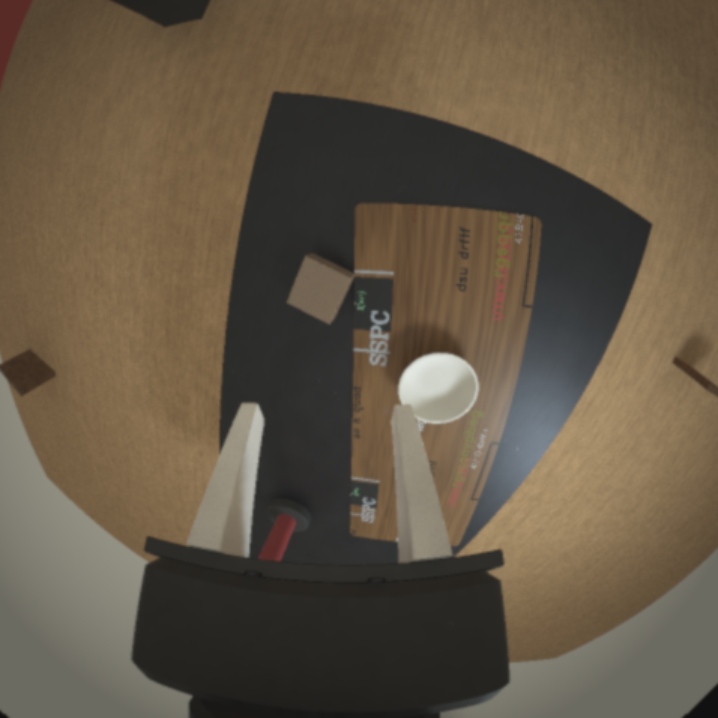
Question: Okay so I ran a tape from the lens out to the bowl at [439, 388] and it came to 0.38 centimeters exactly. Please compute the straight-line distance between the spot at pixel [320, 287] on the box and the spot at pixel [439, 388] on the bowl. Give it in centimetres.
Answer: 21 centimeters

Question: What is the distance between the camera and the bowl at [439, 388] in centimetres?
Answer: About 42 centimeters, going by the photo. Is 0.38 centimeters a typo?

